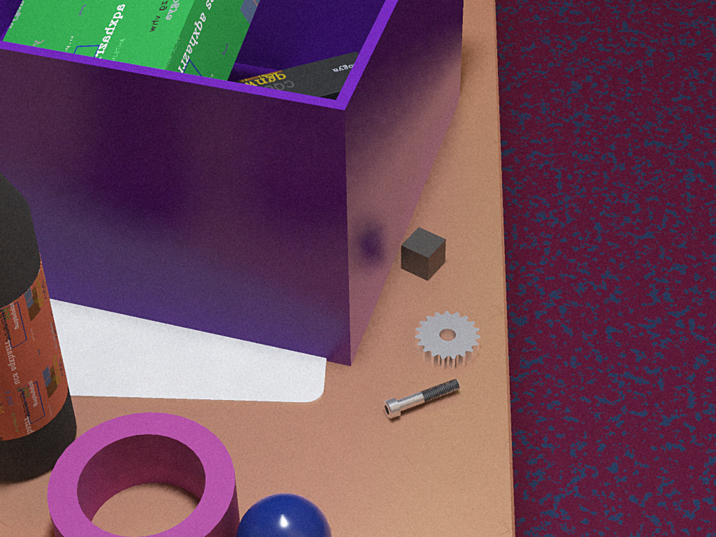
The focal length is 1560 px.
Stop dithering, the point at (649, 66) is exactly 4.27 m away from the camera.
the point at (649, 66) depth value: 4.27 m.
